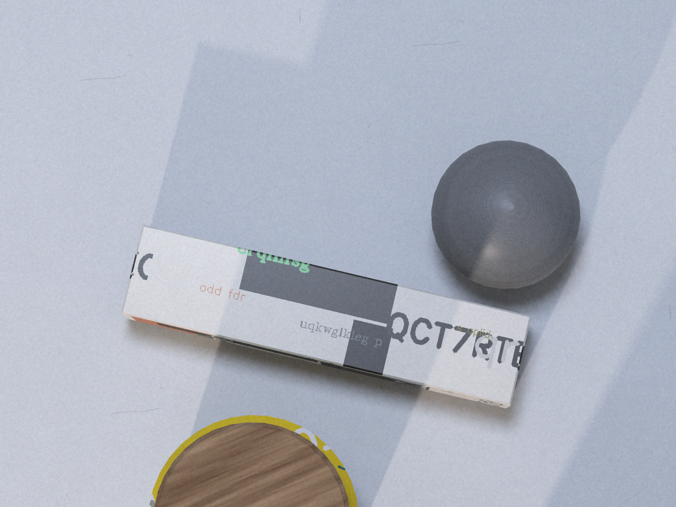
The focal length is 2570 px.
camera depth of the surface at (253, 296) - 114.4 cm
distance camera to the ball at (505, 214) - 111.7 cm
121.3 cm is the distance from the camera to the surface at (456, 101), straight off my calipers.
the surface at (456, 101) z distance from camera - 121.3 cm
